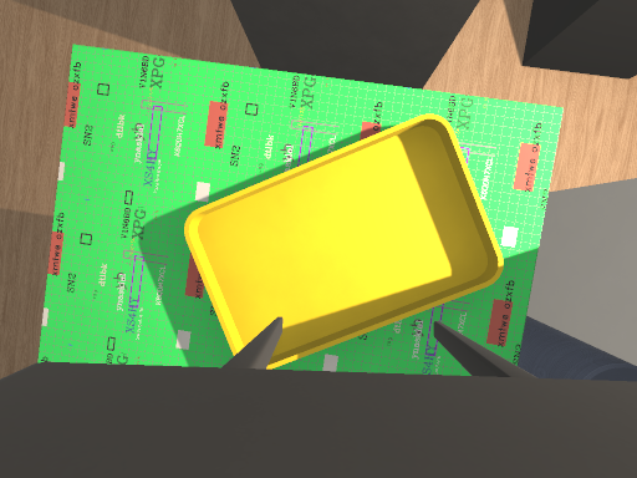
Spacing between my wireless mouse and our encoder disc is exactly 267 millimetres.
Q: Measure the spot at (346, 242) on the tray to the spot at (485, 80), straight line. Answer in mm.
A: 1181 millimetres
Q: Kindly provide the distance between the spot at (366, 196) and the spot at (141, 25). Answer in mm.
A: 1388 millimetres
